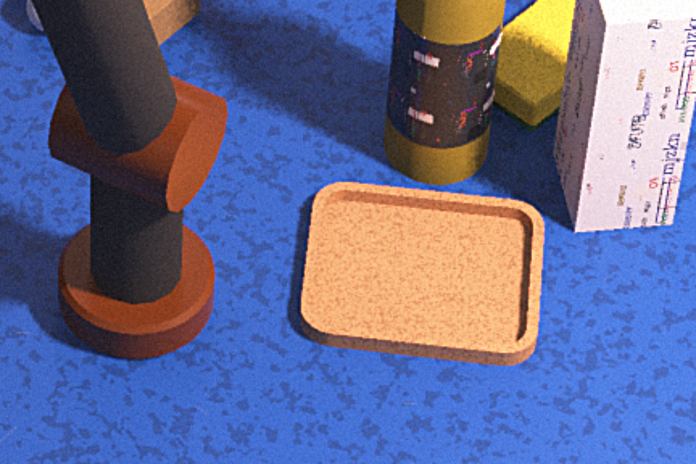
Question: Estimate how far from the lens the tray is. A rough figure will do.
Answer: 8 feet

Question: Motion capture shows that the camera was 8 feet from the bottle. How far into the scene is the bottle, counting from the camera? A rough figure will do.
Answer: 8 feet

